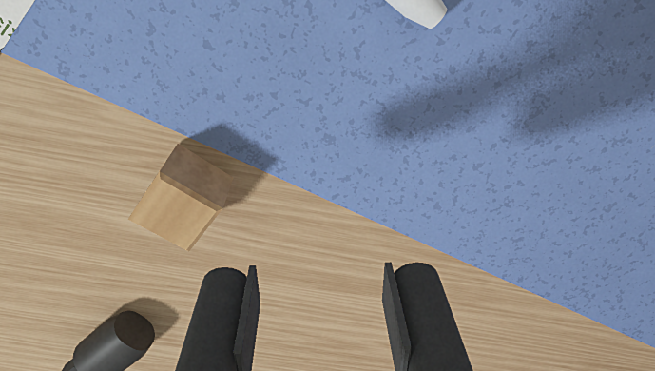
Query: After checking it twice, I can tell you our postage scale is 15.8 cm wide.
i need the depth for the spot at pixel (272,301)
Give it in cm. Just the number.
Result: 17.1
